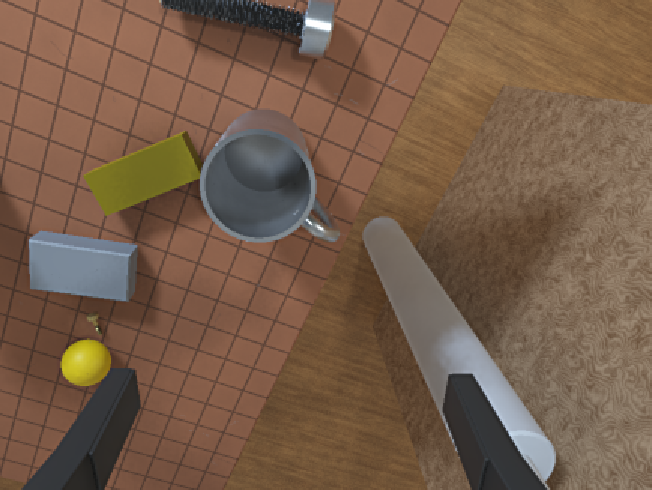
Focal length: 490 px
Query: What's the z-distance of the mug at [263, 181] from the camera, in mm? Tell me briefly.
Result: About 387 mm.
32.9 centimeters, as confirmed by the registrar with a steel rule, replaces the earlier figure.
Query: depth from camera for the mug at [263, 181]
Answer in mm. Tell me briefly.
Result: I'll go with the given 329 mm.
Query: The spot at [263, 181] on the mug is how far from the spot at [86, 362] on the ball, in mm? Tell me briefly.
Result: Straight line: 180 mm.
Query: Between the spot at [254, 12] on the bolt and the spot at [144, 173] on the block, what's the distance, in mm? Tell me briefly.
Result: 117 mm
